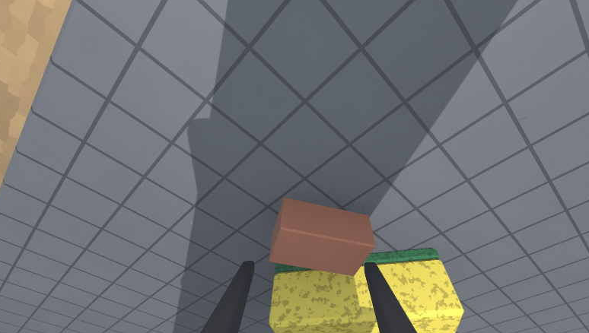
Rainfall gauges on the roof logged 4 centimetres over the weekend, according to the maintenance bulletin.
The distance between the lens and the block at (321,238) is 11 centimetres.
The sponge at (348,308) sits 12 centimetres from the camera.
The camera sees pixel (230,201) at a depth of 12 centimetres.
